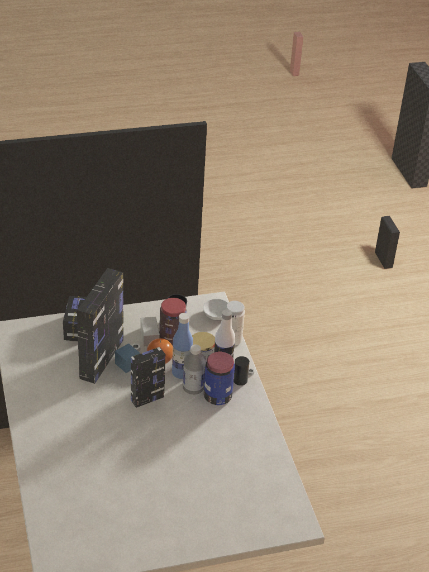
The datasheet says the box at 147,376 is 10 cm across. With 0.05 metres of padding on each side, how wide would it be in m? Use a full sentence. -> That comes to 0.2 metres.
